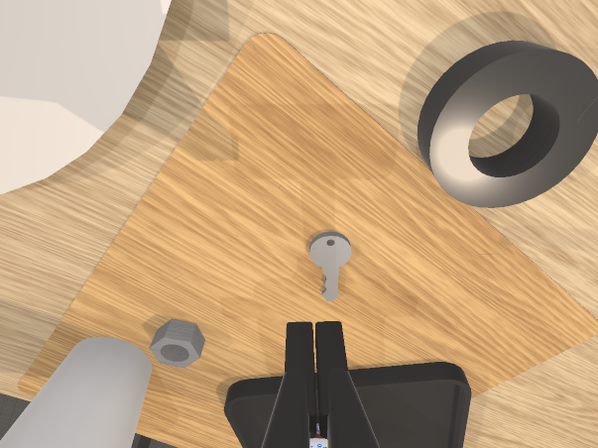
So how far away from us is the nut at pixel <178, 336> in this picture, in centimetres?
Approx. 21 cm

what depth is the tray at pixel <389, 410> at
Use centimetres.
Approx. 26.7 cm

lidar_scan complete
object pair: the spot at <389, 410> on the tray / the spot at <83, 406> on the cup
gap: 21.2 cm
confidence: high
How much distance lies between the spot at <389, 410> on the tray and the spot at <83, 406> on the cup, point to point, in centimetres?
21.2 cm

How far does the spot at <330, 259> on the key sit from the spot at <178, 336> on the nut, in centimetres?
Approx. 10.8 cm

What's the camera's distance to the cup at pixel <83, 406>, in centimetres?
Approx. 20.5 cm

